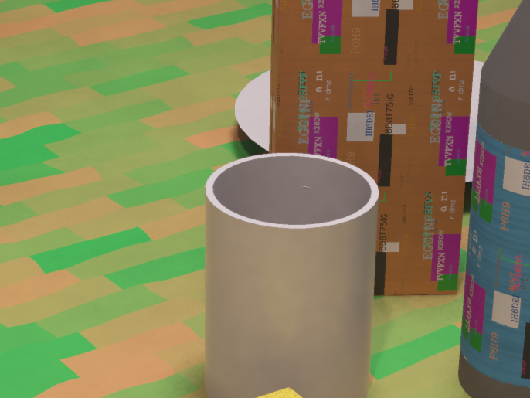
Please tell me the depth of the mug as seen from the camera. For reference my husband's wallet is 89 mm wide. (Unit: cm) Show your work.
True span: about 7.0 cm
Endpoints: (204, 281), (373, 290)
Apparent span = sqrt((373 - 204)^2 + (290 - 281)^2) = 169 px
Focal length: about 1970 px
Depth = focal length * true span / apparent span = 1970 * 7.0 / 169 = 81.6 cm
